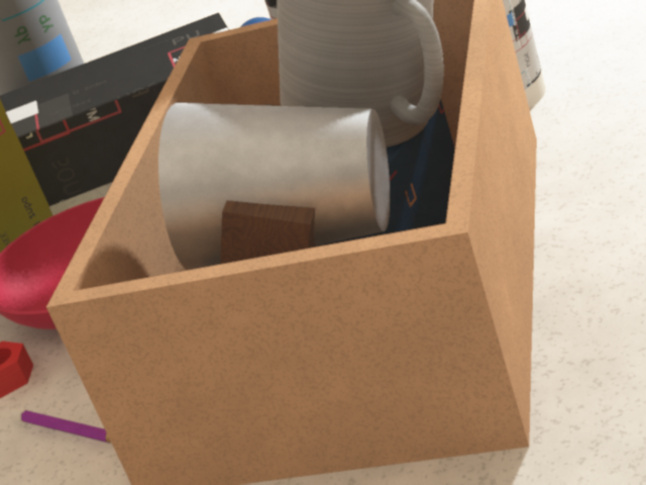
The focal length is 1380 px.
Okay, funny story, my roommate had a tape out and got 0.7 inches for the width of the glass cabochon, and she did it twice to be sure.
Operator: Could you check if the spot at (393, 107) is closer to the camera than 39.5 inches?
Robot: Yes.
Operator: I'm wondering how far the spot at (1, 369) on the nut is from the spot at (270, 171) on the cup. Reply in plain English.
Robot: Going straight from the spot at (270, 171) on the cup to the spot at (1, 369) on the nut covers 9.6 inches.
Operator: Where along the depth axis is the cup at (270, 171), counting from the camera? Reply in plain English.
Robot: The cup at (270, 171) sits 26.3 inches from the camera.
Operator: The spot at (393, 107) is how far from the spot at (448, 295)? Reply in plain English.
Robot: The straight-line distance between the spot at (448, 295) and the spot at (393, 107) is 7 inches.
